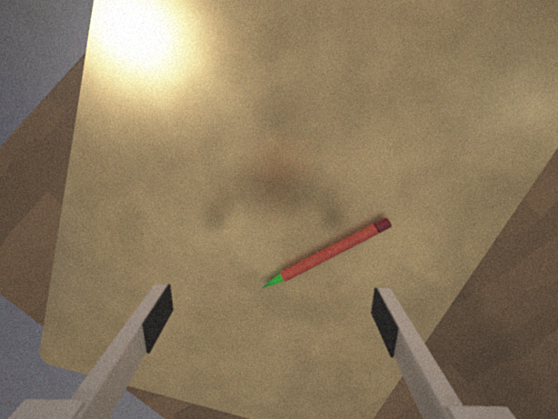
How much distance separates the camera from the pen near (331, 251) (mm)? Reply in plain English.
The camera sees the pen near (331, 251) at a depth of 190 millimeters.
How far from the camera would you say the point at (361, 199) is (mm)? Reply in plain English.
The camera sees the point at (361, 199) at a depth of 186 millimeters.
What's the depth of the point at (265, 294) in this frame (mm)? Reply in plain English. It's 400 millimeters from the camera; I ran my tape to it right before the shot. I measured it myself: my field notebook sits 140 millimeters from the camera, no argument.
Seen from the camera, the point at (265, 294) lies at a depth of 400 millimeters.
